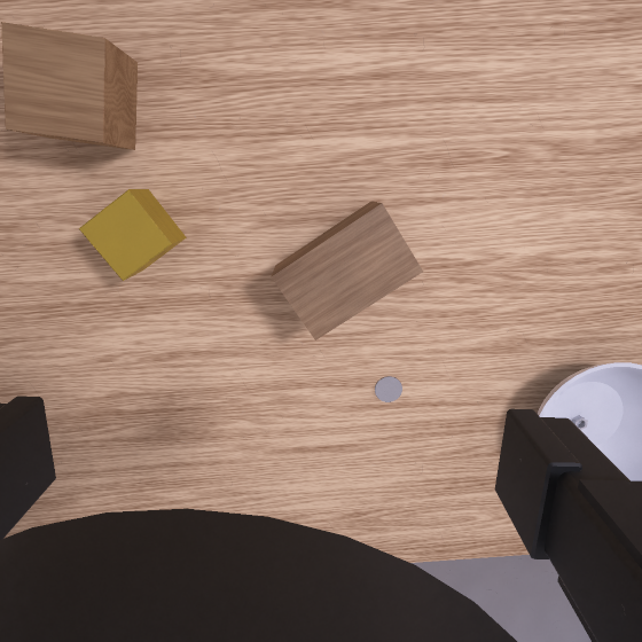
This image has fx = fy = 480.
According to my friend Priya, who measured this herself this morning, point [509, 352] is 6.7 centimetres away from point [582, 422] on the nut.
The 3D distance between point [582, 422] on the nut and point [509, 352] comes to 6.7 centimetres.
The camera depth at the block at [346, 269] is 23.5 centimetres.
